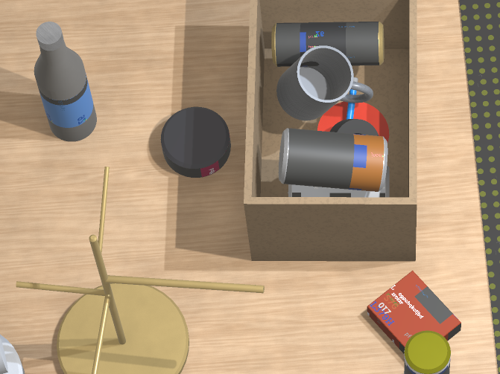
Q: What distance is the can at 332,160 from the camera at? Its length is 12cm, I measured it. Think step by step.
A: True span = 12.0 cm (as stated)
Endpoints: (280, 155), (386, 164)
Span in the image = sqrt((386 - 280)**2 + (164 - 155)**2) = 106 px
Focal length ~ 2420 px
Distance from the camera = focal length * true span / span in the image = 2420 * 12.0 / 106 = 274.0 cm
